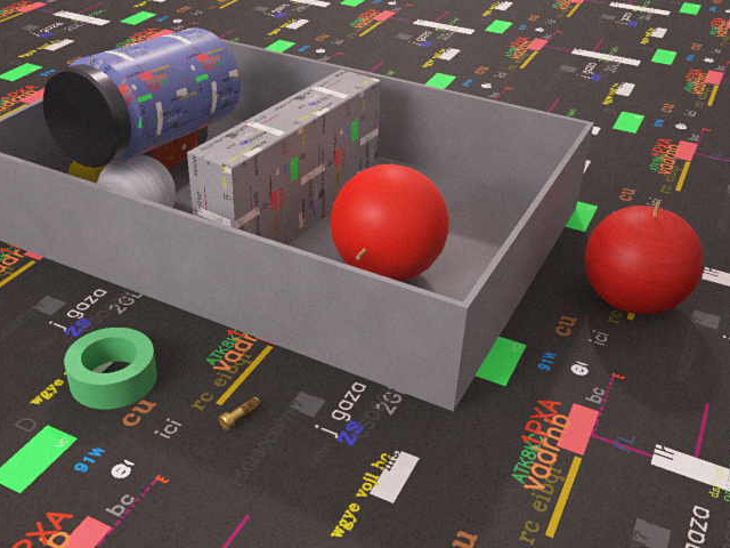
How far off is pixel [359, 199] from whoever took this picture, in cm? Approx. 53.8 cm.
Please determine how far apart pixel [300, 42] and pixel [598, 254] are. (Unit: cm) Approx. 53.3 cm.
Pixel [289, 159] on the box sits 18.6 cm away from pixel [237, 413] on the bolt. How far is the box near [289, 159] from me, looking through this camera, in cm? Approx. 56 cm.
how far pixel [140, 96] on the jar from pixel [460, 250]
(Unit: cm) Approx. 24.1 cm.
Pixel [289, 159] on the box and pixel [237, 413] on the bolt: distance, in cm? 18.6 cm.
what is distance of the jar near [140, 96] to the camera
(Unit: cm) Approx. 53.7 cm.
